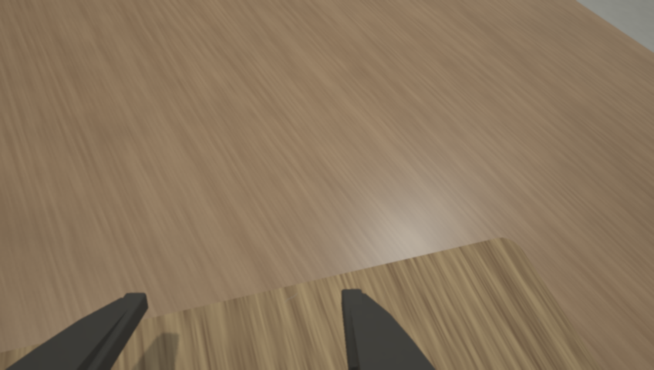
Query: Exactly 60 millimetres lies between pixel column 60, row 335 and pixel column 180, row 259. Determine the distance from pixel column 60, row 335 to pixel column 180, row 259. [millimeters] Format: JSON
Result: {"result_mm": 60}
